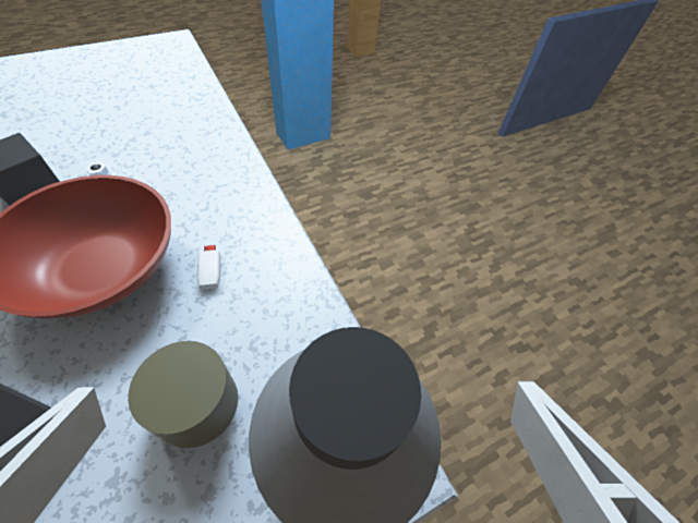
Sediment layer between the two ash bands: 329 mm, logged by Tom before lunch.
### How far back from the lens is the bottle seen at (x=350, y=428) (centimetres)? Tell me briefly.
The depth is 8.1 cm.

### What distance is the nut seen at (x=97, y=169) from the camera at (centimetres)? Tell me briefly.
Its depth is about 31.4 cm.

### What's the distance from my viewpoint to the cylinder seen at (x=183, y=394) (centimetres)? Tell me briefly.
The cylinder seen at (x=183, y=394) sits about 18.1 cm away.

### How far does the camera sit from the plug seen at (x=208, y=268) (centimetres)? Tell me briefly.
That's 25.6 cm.

